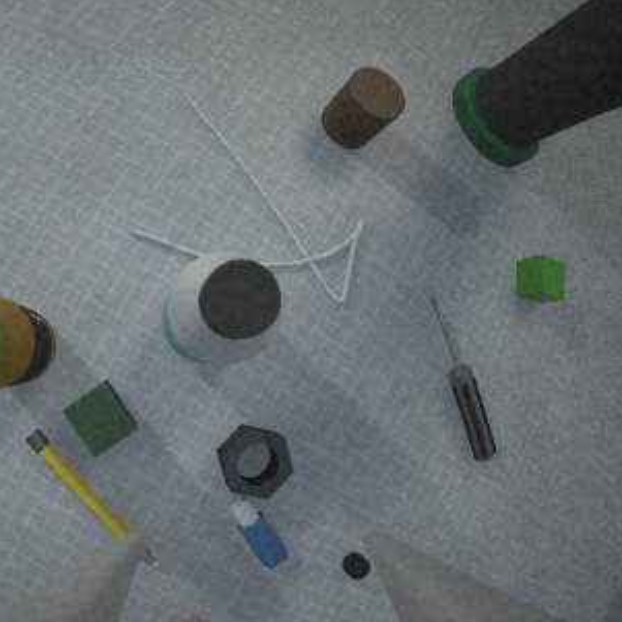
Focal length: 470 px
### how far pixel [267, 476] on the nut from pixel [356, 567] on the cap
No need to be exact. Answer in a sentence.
The straight-line distance between pixel [267, 476] on the nut and pixel [356, 567] on the cap is 9 centimeters.

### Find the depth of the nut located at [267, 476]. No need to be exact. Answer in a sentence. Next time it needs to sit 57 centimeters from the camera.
The camera is separated from the nut located at [267, 476] by 26 centimeters.

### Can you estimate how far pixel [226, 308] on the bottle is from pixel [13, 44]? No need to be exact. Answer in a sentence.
The straight-line distance between pixel [226, 308] on the bottle and pixel [13, 44] is 26 centimeters.

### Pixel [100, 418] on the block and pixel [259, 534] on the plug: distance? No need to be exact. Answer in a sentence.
The 3D distance between pixel [100, 418] on the block and pixel [259, 534] on the plug comes to 12 centimeters.

